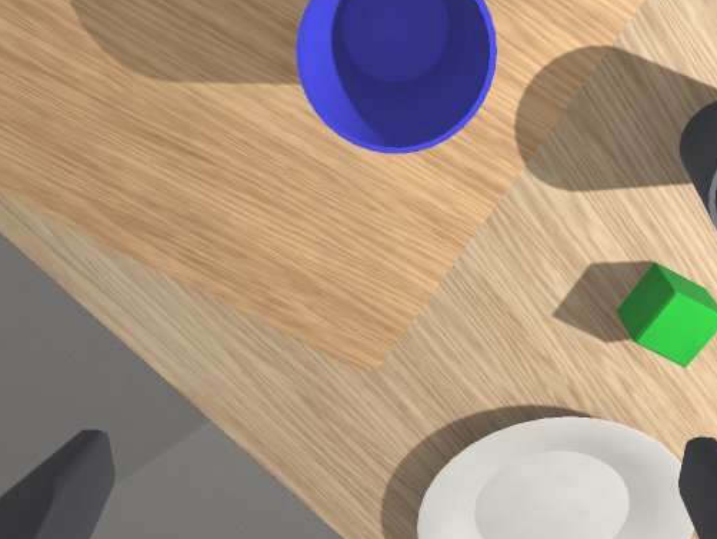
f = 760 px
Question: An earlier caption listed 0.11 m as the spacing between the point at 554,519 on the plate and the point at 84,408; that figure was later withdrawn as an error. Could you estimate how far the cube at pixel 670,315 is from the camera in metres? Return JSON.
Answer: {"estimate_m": 0.437}

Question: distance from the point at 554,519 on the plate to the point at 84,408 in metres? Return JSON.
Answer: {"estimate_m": 1.351}

